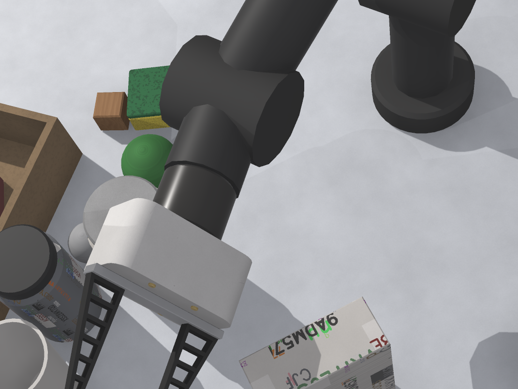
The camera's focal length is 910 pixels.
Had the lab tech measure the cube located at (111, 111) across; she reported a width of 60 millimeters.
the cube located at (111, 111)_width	60 millimeters
